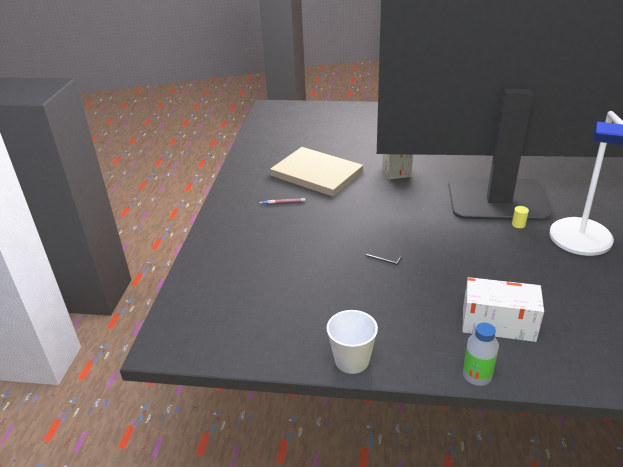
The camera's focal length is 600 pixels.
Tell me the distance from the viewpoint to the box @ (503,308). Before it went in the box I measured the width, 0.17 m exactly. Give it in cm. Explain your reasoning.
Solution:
True size ≈ 17.0 cm (given)
Edge pixels: (464, 304), (543, 314)
Size in the image = √((543 - 464)² + (314 - 304)²) = 80 px
Distance from the camera = focal length × true size / size in the image = 600 × 17.0 / 80 = 127.5 cm
